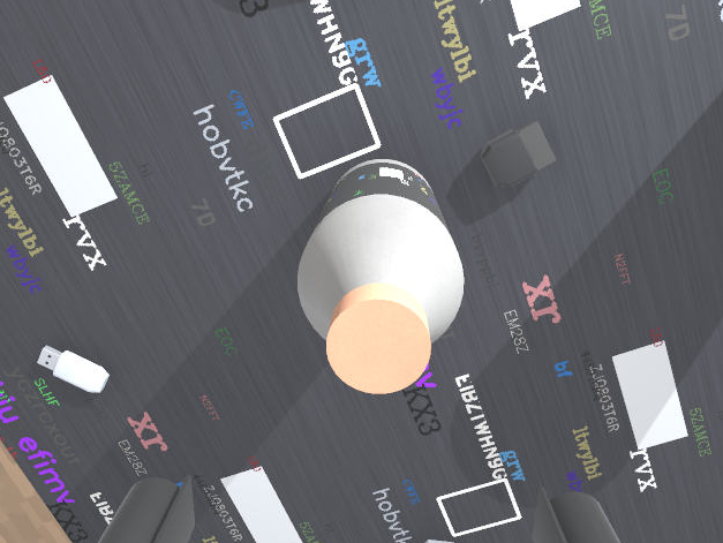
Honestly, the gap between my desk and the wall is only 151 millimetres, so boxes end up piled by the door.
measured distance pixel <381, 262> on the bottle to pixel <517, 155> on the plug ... 146 millimetres.
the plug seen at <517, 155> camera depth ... 290 millimetres.
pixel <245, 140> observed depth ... 309 millimetres.
